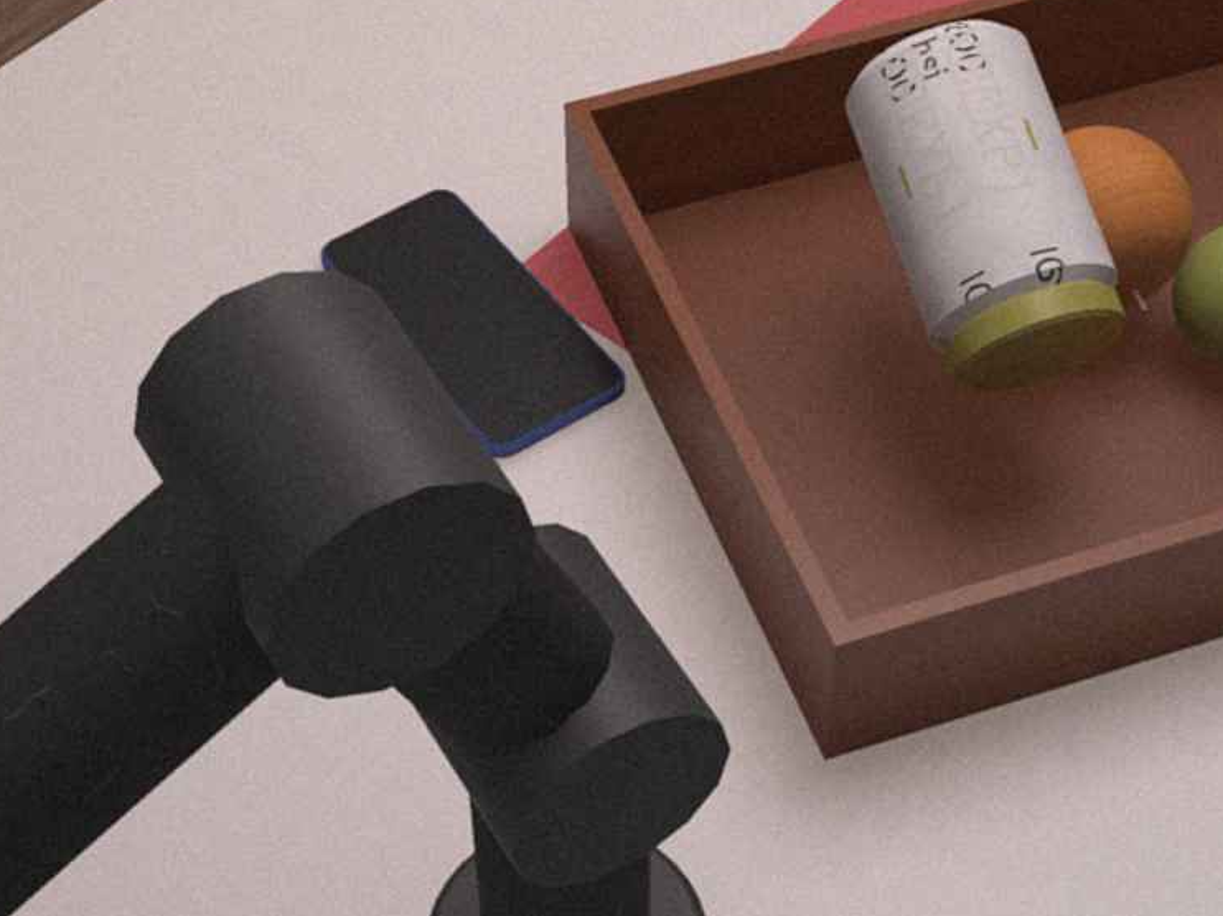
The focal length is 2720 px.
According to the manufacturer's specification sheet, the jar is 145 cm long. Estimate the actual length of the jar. Roughly 145 millimeters. The 145 cm figure must have the wrong number or unit.
